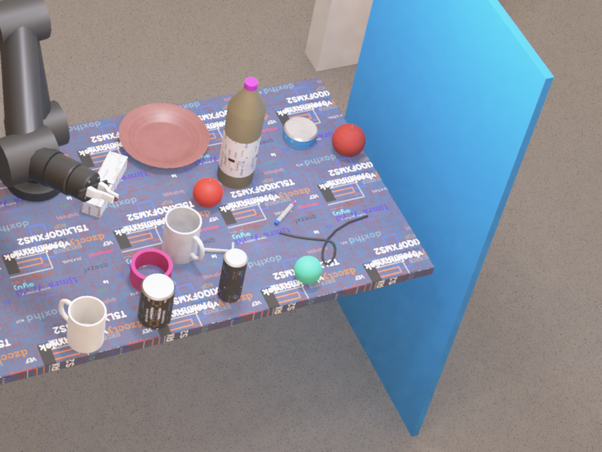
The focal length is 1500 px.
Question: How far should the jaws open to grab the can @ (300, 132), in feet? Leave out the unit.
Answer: 0.3

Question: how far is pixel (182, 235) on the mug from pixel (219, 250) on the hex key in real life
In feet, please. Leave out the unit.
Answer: 0.4

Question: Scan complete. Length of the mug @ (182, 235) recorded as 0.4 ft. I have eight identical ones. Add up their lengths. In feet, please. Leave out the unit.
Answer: 3.2

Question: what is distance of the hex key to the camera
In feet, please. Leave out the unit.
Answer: 10.8

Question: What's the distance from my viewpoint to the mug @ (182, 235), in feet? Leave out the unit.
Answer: 10.5

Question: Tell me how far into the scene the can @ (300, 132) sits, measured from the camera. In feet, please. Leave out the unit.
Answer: 11.6

